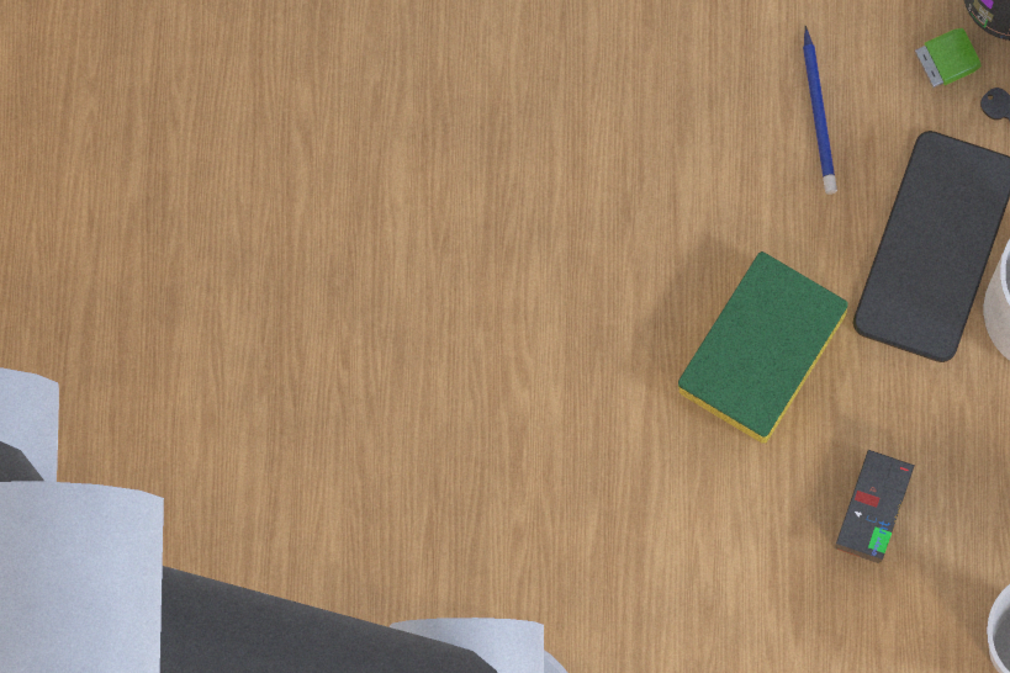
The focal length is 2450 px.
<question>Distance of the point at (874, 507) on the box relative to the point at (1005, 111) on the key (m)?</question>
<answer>0.3</answer>
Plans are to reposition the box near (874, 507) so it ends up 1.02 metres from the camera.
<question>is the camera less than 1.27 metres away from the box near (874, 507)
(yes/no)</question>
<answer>no</answer>
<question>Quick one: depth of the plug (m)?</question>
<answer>1.69</answer>
